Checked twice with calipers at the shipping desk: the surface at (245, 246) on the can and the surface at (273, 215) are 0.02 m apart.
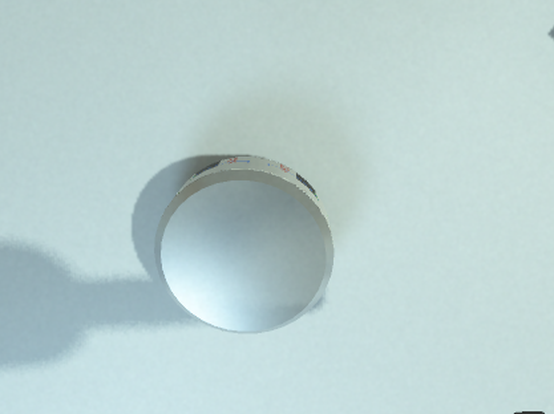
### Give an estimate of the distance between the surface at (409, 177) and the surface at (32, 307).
0.221 m

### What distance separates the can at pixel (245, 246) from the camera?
0.231 m

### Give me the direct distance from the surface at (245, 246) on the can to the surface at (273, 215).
0.02 m

